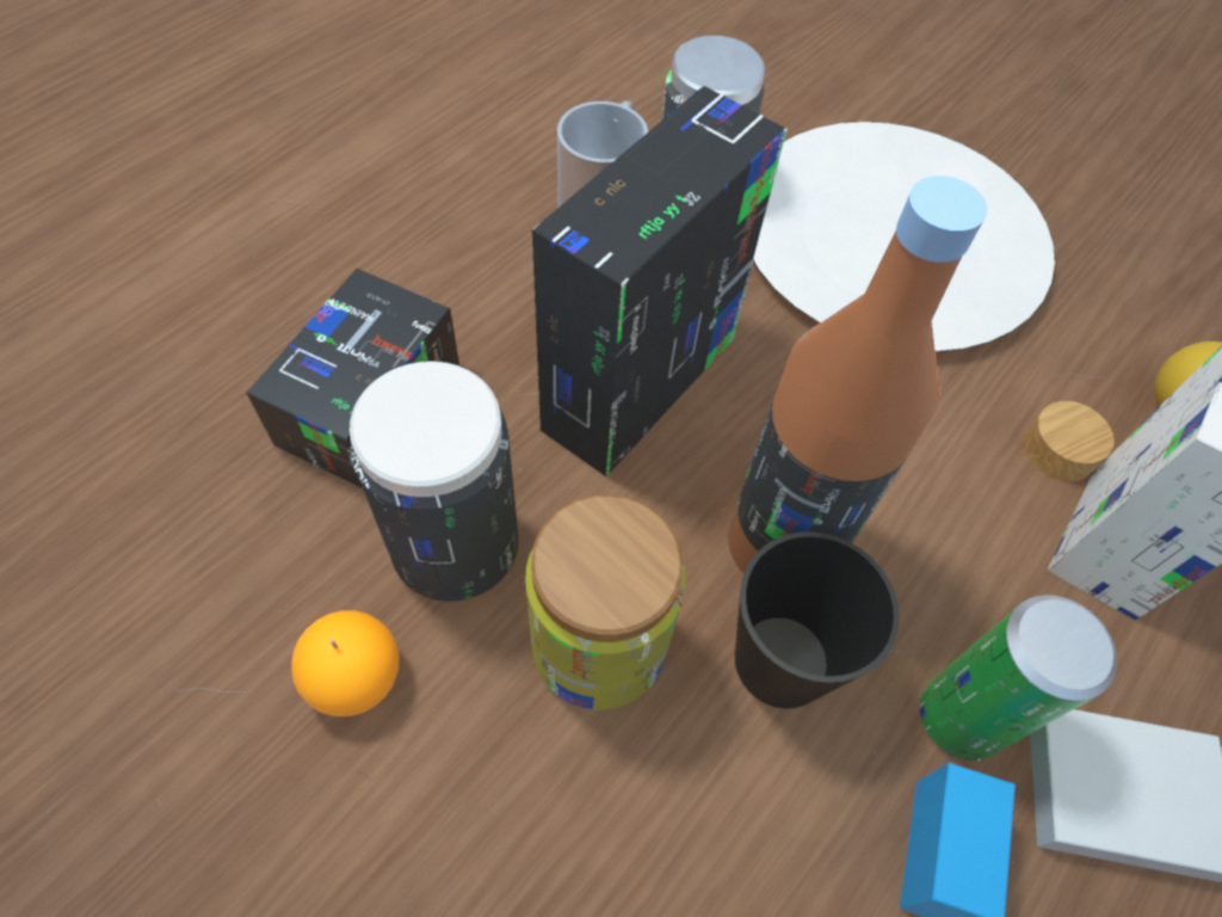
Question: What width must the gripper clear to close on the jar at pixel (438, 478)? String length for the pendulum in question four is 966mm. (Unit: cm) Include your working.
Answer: Depth ≈ 47.3 cm
Endpoints: (370, 508), (510, 453)
Size in the image = sqrt((510 - 370)^2 + (508 - 453)^2) = 150 px
Focal length ≈ 890 px
Physical size = depth * size in the image / focal length = 47.3 * 150 / 890 = 8.0 cm
